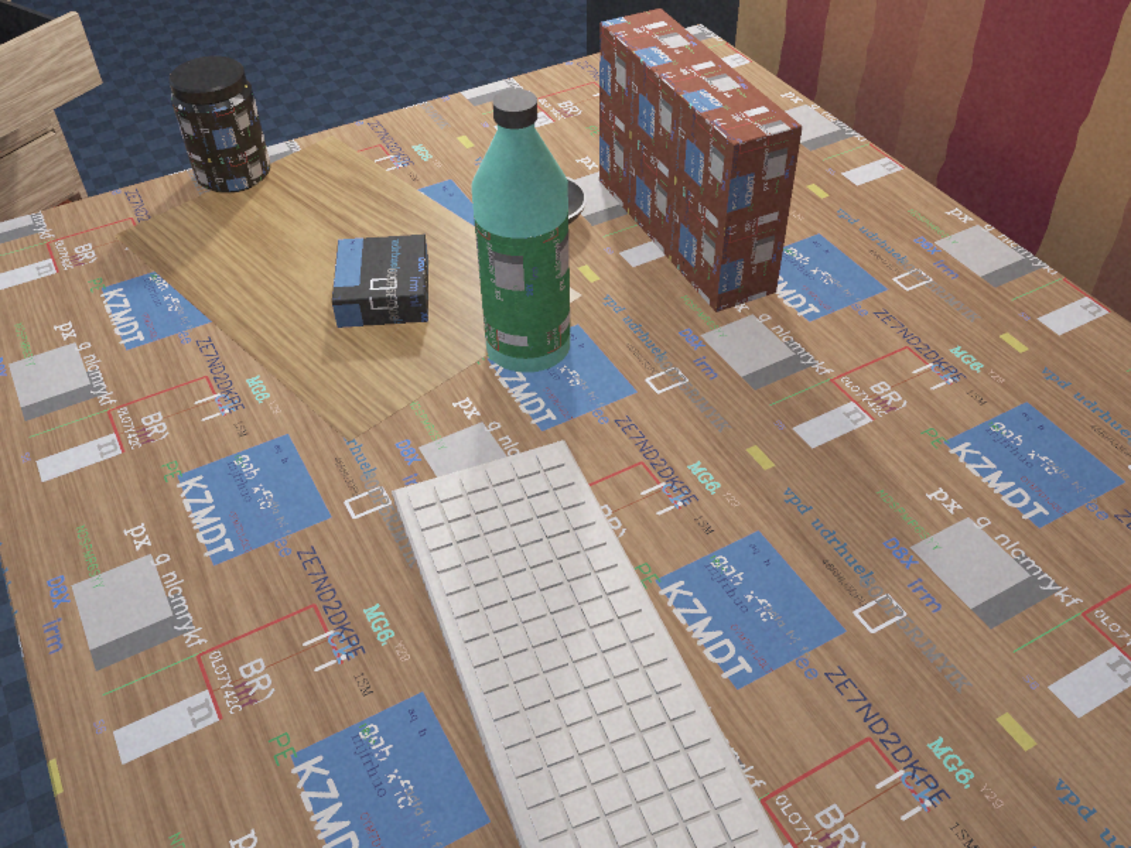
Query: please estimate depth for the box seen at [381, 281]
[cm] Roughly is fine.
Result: Approximately 89 centimetres
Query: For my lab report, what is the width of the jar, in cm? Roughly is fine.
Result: Approximately 7 centimetres
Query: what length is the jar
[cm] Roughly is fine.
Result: Approximately 12 centimetres
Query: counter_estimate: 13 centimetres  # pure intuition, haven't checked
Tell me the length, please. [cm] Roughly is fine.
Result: Approximately 12 centimetres
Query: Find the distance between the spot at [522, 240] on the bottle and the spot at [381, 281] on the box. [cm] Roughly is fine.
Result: Approximately 18 centimetres
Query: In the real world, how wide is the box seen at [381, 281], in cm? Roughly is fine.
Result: Approximately 8 centimetres
